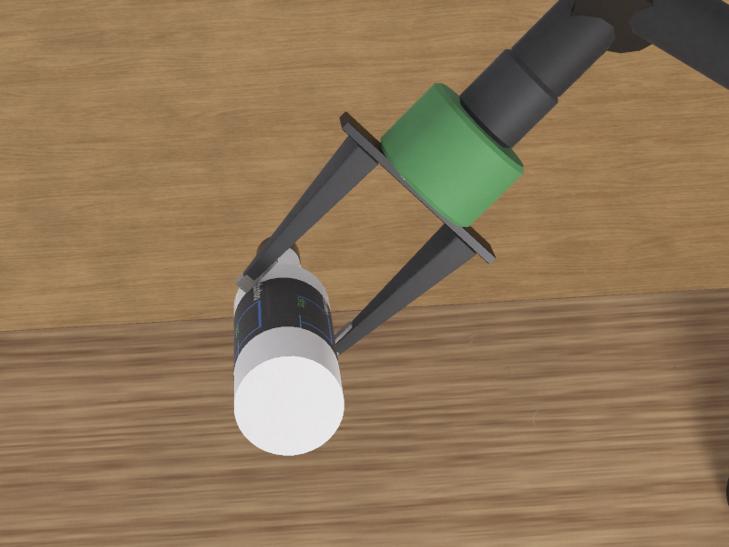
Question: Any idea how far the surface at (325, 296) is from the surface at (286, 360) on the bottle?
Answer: Approx. 12.7 centimeters

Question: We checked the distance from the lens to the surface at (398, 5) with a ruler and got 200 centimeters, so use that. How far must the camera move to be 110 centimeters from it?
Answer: 90 centimeters

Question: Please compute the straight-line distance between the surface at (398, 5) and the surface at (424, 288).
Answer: Approx. 113.9 centimeters

